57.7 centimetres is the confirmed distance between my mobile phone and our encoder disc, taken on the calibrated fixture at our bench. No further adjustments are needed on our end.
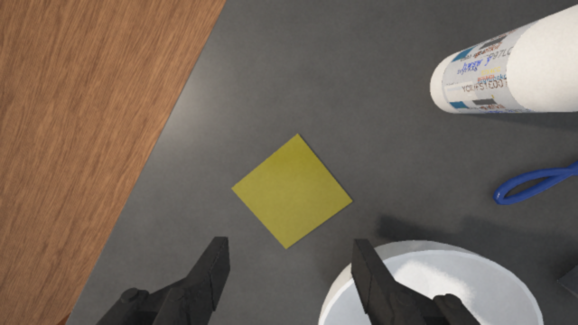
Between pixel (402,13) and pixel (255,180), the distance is 17.9 centimetres.
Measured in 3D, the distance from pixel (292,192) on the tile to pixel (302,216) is 2.5 centimetres.
